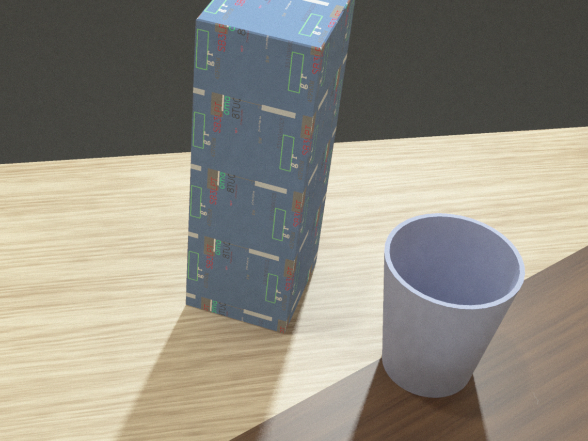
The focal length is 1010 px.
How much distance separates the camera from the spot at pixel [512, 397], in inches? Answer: 24.9 in.
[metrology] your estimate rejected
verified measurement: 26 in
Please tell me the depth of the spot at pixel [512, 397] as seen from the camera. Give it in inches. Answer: 26 in.
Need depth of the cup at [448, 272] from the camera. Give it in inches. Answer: 26.3 in.
